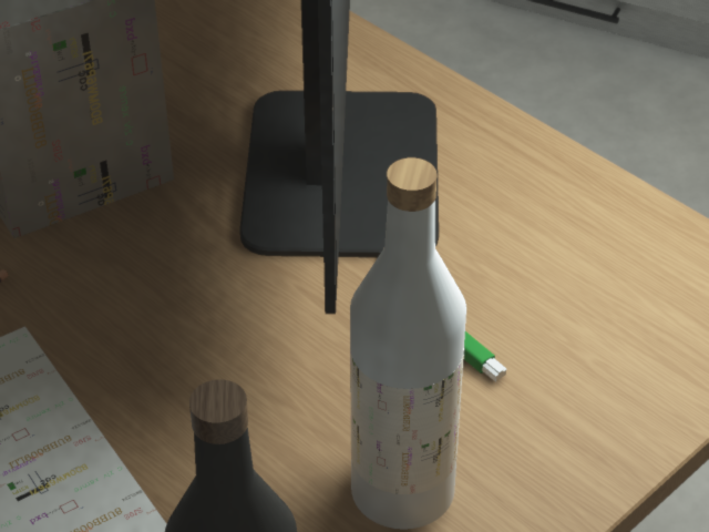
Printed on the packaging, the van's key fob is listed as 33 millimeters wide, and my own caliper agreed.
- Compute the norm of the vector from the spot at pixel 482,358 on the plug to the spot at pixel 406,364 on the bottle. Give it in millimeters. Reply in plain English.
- Between the spot at pixel 482,358 on the plug and the spot at pixel 406,364 on the bottle, the distance is 231 millimeters.
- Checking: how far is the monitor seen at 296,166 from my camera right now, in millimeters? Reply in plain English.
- The depth at the monitor seen at 296,166 is 1414 millimeters.
